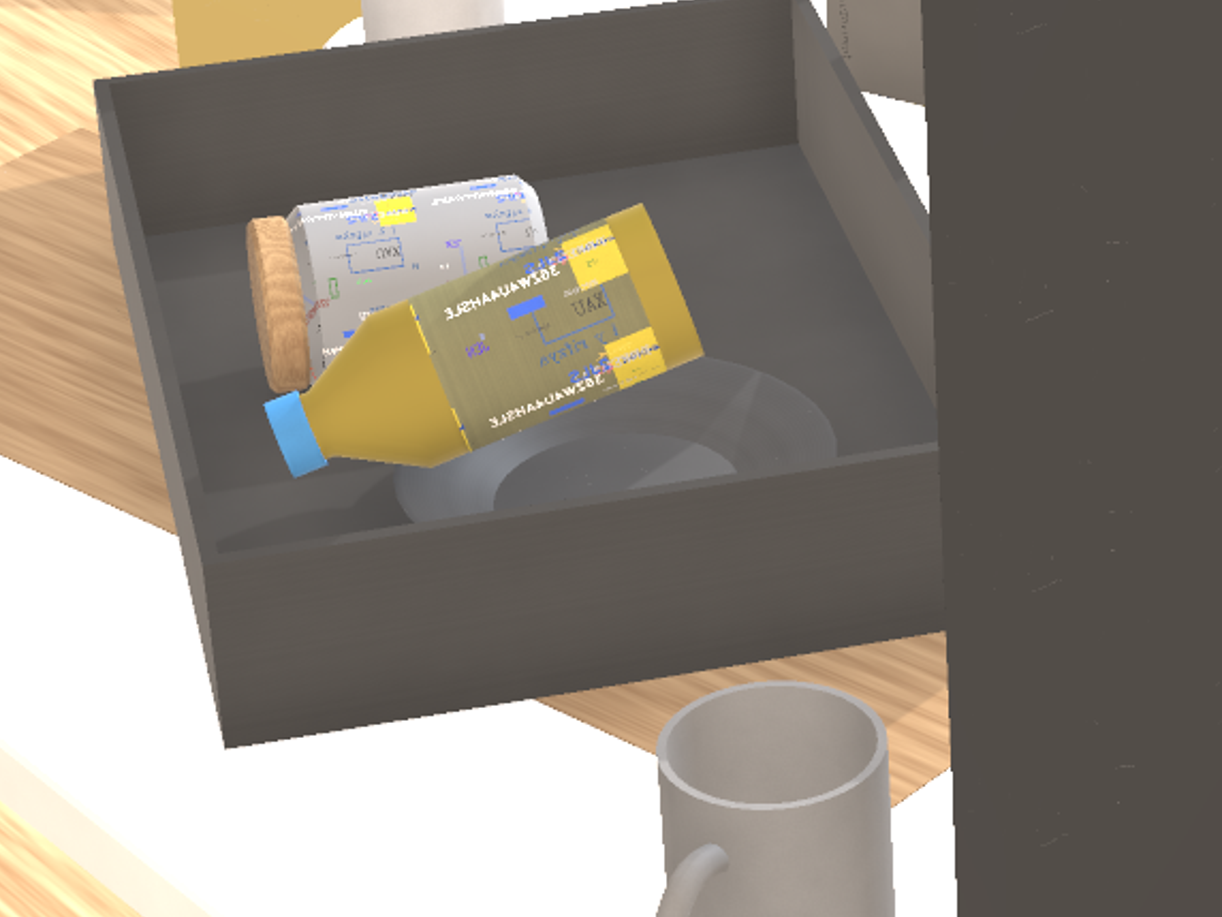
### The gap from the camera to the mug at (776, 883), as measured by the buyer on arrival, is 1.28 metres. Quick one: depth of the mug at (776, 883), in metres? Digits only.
1.28

